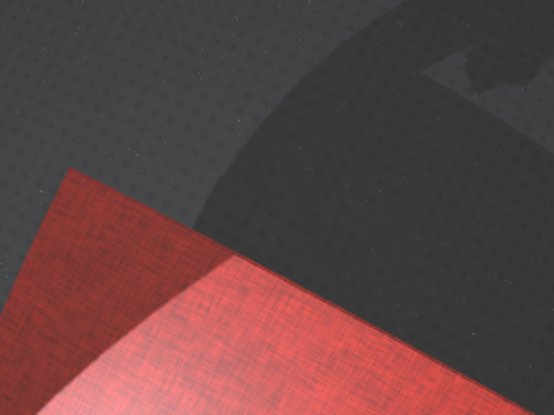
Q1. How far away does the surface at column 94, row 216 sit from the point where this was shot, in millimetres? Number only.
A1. 311

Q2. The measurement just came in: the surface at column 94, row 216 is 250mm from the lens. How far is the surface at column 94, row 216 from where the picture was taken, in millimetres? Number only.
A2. 250

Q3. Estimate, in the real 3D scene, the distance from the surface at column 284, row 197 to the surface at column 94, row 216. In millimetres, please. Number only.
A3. 741

